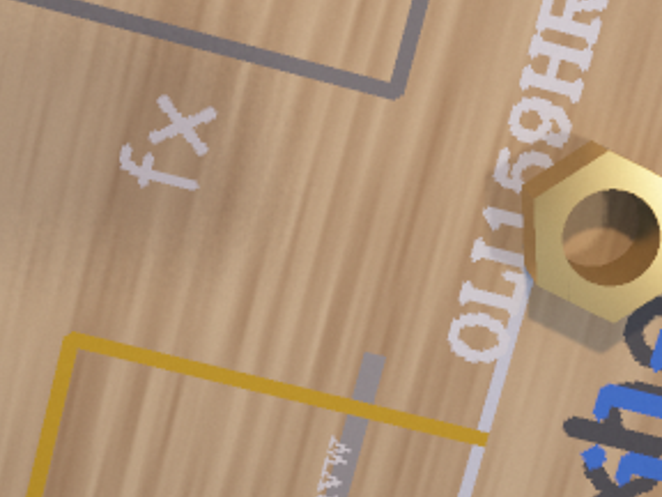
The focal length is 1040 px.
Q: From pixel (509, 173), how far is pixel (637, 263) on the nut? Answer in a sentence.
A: The segment joining pixel (637, 263) on the nut and pixel (509, 173) has a length of 3.4 cm.
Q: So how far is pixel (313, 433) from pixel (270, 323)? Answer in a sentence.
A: Pixel (313, 433) and pixel (270, 323) are 2.8 cm apart.
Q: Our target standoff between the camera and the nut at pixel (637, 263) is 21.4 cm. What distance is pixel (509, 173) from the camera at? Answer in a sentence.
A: The depth of pixel (509, 173) is 23 cm.
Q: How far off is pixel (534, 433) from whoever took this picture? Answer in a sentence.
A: The camera depth at pixel (534, 433) is 24.4 cm.
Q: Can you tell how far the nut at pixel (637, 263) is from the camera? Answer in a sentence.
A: The nut at pixel (637, 263) has a depth from the camera of 22.3 cm.
